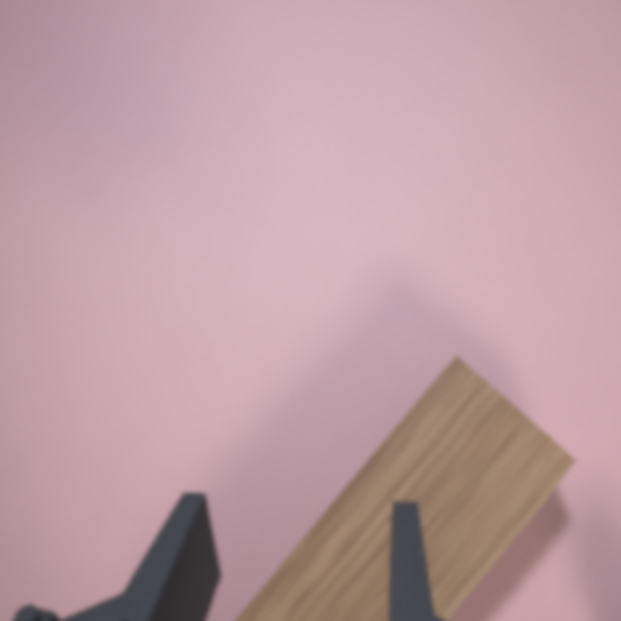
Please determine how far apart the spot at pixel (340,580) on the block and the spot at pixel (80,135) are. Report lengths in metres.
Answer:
0.248
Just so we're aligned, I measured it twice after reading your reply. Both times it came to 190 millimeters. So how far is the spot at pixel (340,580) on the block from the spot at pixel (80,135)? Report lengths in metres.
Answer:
0.19
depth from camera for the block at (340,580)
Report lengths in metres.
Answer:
0.139
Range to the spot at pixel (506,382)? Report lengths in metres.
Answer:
0.173
